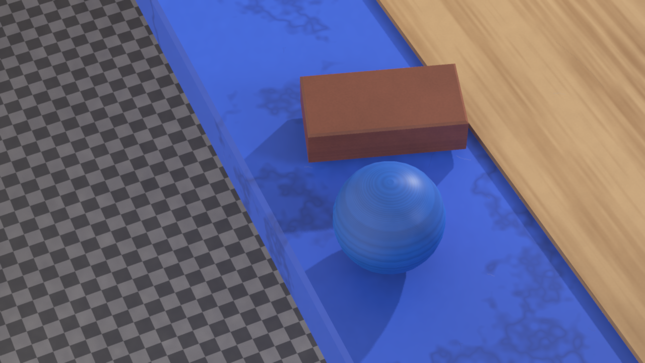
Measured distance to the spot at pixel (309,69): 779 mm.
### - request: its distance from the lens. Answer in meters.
0.779 m.

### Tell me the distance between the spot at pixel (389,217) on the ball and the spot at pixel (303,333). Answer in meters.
Around 1.135 m.

